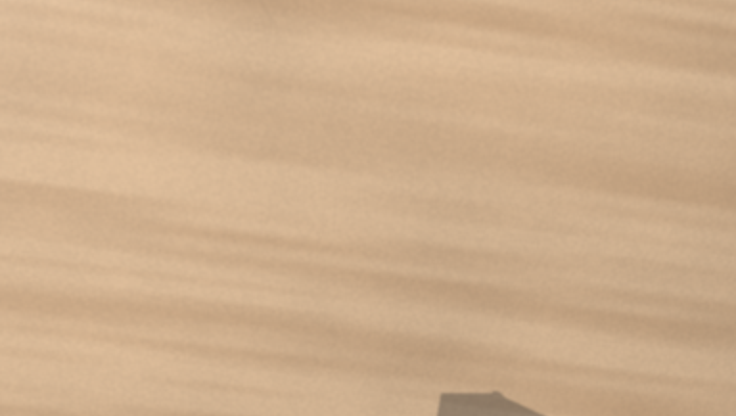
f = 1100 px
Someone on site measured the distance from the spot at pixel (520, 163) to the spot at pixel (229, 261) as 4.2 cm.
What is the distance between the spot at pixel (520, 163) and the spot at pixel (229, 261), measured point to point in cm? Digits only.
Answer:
4.2
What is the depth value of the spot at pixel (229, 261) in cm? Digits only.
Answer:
15.1
